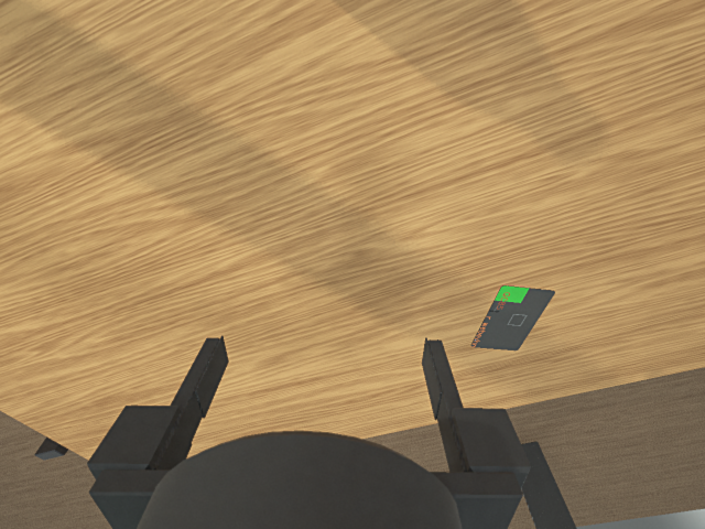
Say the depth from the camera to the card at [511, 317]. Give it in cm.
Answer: 35cm
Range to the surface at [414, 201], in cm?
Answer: 27cm
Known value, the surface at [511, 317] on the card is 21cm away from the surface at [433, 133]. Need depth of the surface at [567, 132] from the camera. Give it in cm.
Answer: 24cm
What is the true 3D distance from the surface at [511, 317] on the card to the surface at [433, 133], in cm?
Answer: 21cm
